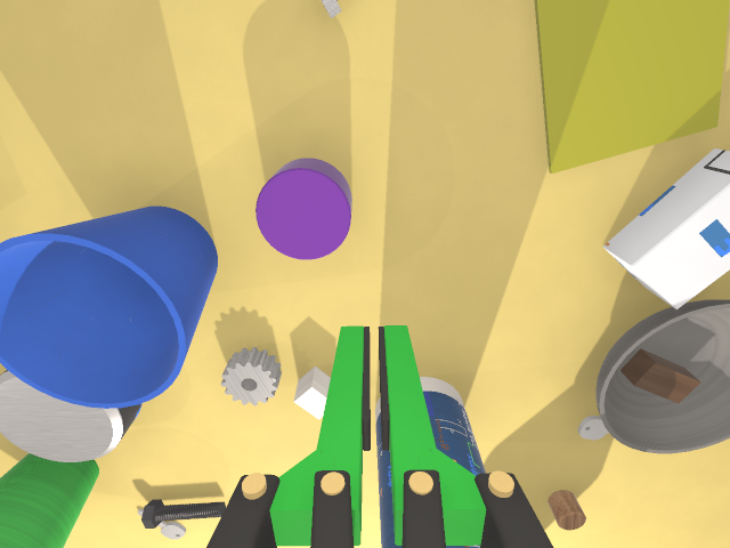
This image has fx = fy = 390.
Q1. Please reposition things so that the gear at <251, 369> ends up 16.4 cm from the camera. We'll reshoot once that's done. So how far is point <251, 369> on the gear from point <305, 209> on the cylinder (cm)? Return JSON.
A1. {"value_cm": 12.4}

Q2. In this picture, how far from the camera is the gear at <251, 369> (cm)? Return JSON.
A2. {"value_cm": 26.2}

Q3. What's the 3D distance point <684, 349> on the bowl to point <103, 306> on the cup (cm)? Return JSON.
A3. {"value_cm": 38.1}

